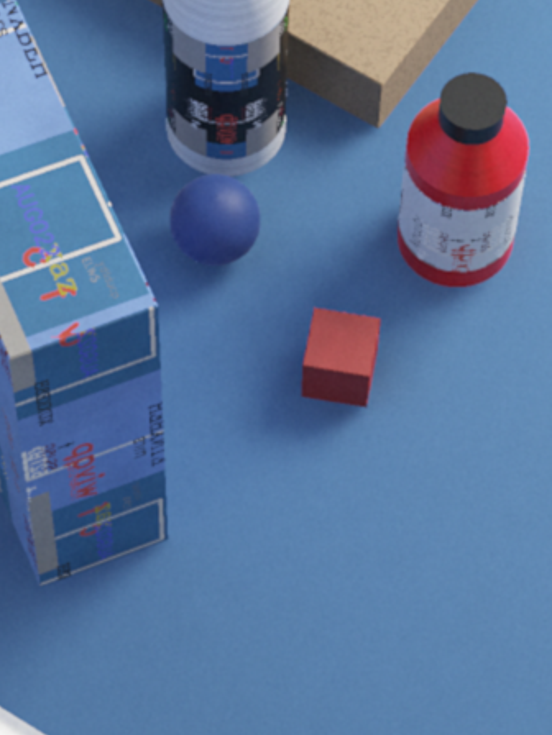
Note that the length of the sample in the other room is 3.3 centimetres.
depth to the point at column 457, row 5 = 144.9 centimetres.
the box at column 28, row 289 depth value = 114.7 centimetres.
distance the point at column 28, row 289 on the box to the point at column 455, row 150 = 25.3 centimetres.
